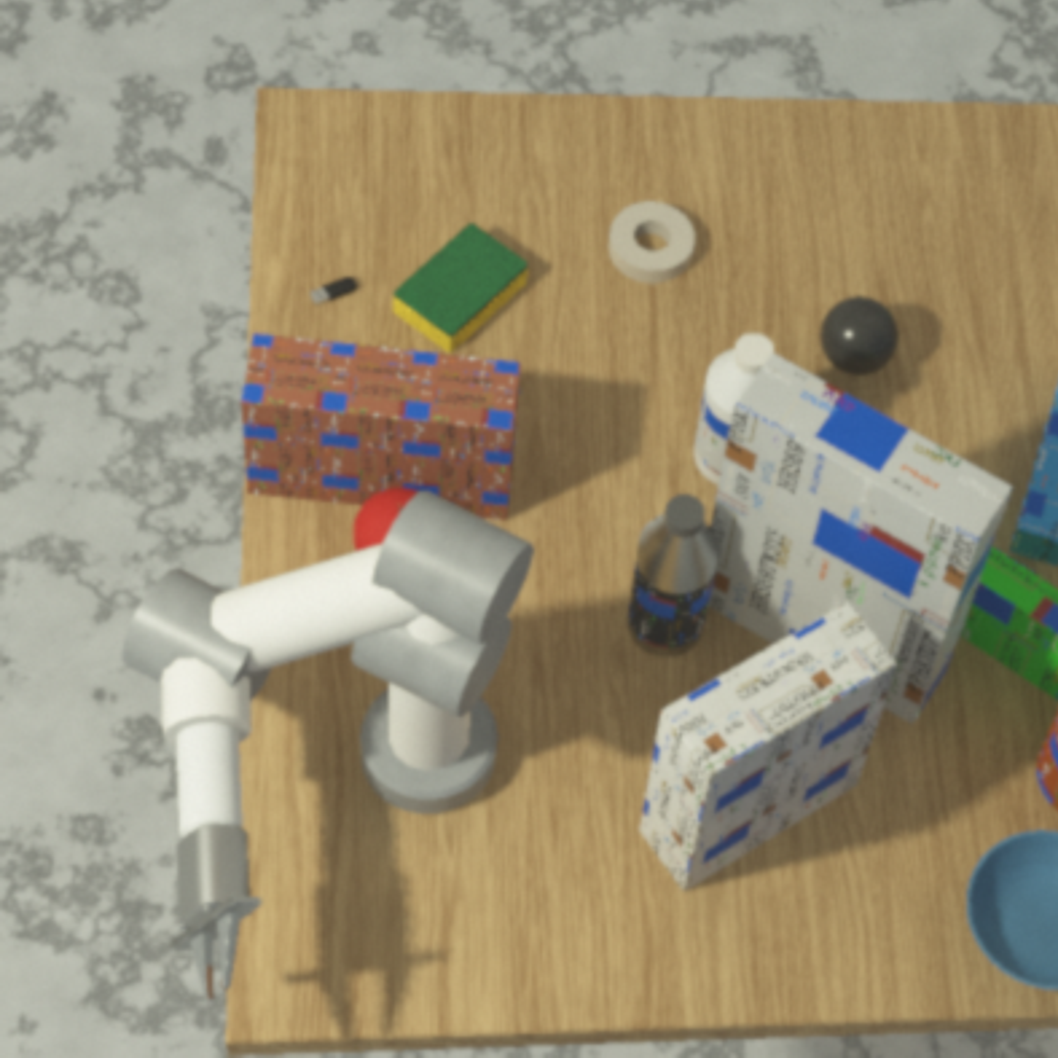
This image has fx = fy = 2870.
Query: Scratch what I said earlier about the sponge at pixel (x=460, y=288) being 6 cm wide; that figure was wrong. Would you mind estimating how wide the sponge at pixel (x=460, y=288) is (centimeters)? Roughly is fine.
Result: That'd be about 7 cm.
